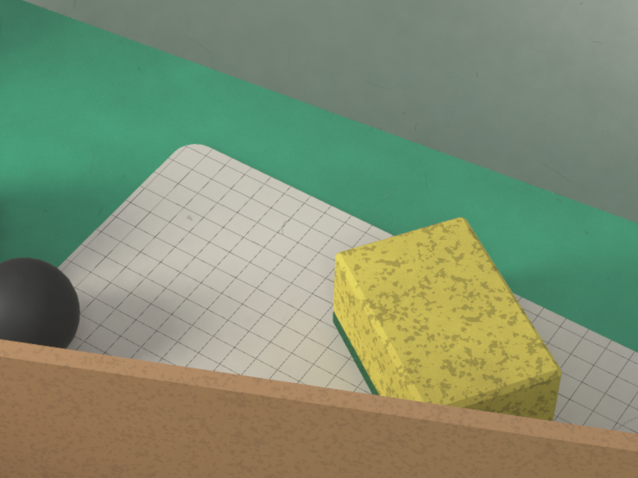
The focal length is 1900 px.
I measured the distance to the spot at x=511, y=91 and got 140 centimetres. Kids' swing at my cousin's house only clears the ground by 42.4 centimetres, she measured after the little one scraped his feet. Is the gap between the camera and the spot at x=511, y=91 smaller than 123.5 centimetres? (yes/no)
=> No
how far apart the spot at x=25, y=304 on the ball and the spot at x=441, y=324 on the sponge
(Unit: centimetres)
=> Approximately 18.4 centimetres
